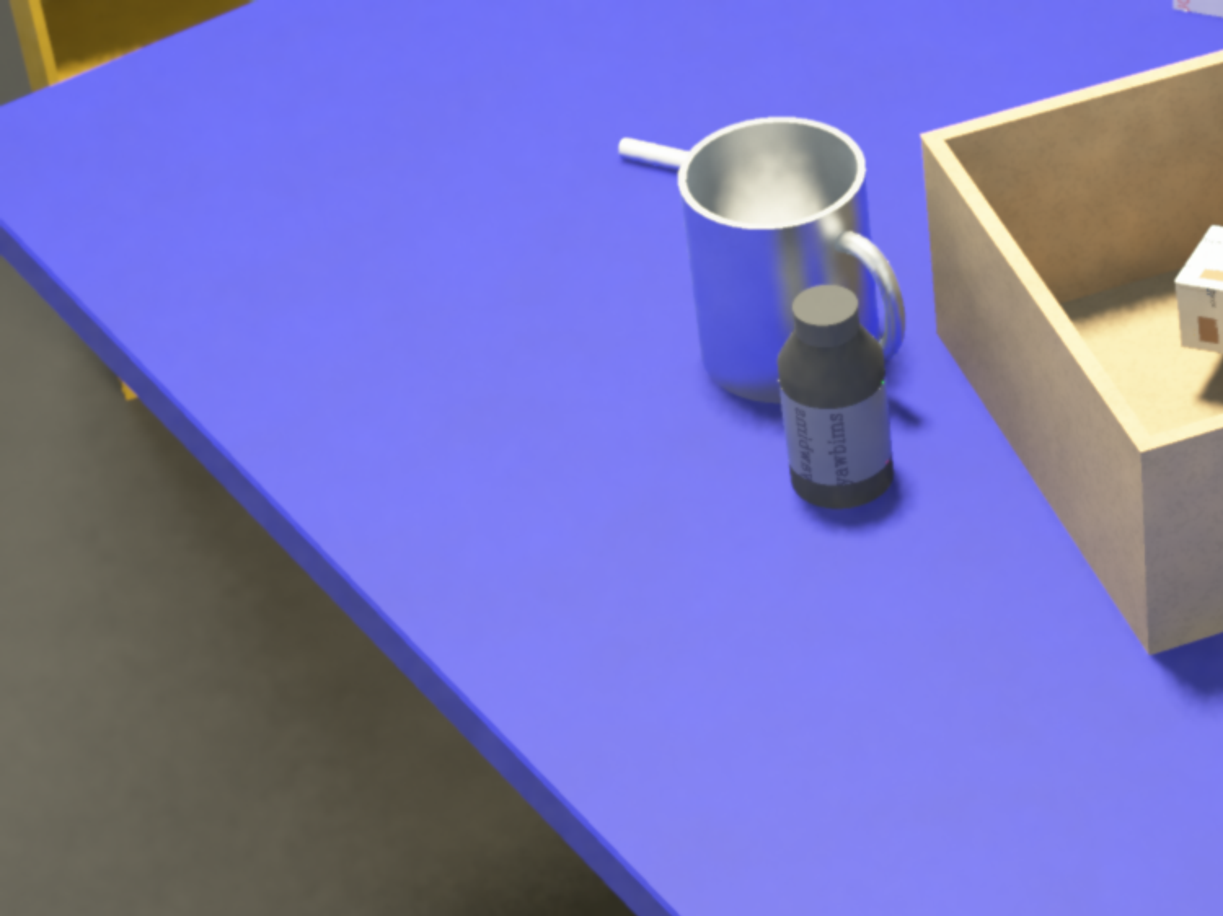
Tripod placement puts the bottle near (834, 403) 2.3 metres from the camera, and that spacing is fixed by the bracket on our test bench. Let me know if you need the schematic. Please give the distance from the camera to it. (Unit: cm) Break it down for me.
Depth = 230.0 cm (from the question)
There's nothing to calculate: the depth is 230.0 cm.
